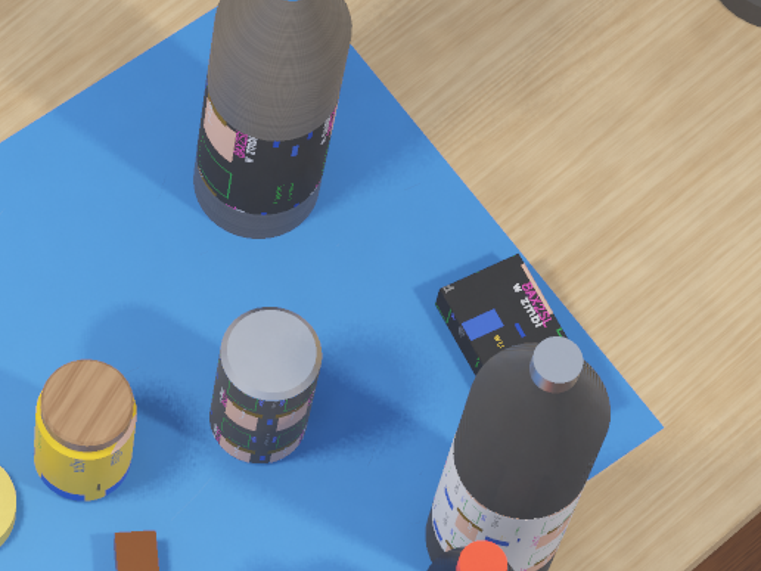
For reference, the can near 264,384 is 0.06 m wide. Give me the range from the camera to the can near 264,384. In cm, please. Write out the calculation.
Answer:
Real size = 6.0 cm (as stated)
Edge pixels: (216, 375), (313, 395)
Size in pixels = √((313 − 216)² + (395 − 375)²) = 99 px
Focal length ≈ 3880 px
Distance from the camera = focal length × real size ÷ size in pixels = 3880 × 6.0 ÷ 99 = 235.2 cm
